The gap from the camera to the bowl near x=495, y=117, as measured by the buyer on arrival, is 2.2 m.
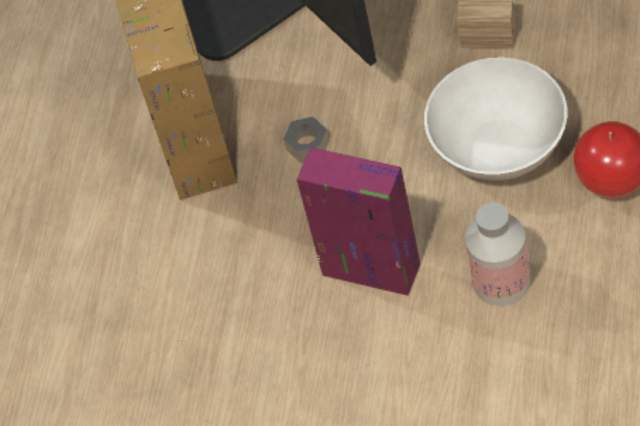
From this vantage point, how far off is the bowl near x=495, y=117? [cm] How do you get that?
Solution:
Distance ≈ 220.0 cm (your figure)
Answer: 220.0 cm
